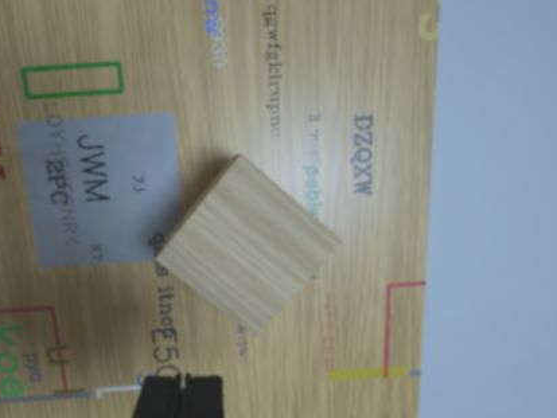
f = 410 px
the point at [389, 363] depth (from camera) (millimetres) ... 235
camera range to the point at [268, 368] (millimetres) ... 224
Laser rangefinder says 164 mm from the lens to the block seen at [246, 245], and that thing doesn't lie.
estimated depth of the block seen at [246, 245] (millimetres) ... 164
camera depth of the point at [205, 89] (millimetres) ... 202
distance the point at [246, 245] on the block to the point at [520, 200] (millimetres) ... 155
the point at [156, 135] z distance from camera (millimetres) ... 200
